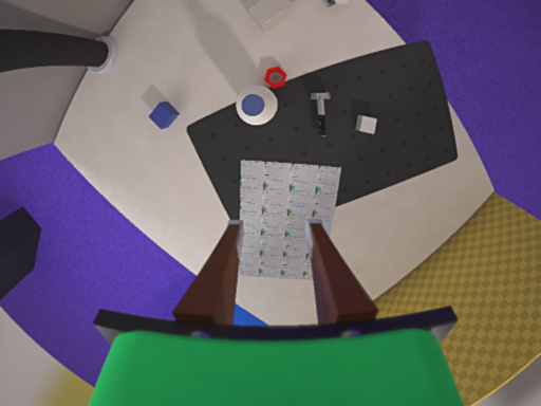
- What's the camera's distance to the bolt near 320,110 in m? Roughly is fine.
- approximately 0.46 metres
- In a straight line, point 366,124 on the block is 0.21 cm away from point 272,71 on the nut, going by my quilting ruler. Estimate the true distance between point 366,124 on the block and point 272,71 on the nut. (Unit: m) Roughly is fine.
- That 0.21 cm doesn't fit this picture. I'd estimate 0.21 metres.
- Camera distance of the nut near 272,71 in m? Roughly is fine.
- approximately 0.44 metres
